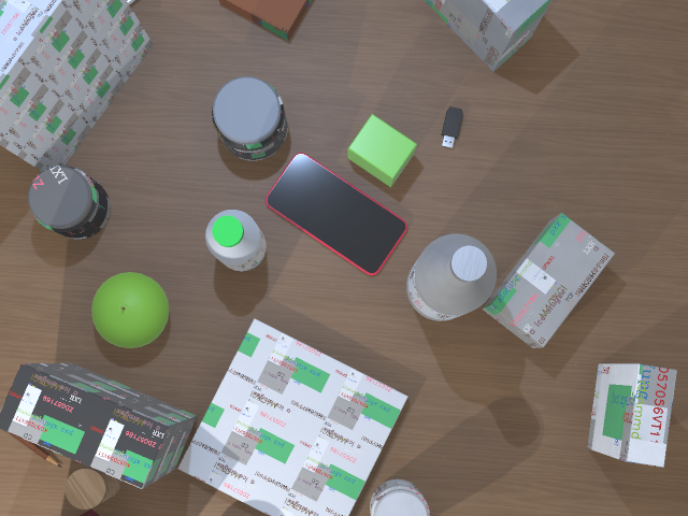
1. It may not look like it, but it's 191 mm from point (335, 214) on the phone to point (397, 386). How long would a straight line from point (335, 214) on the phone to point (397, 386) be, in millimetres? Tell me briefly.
191 mm
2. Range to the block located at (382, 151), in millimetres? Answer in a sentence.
It's 1185 mm away.
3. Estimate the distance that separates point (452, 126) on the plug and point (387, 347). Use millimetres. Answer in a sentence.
It comes to 244 mm.
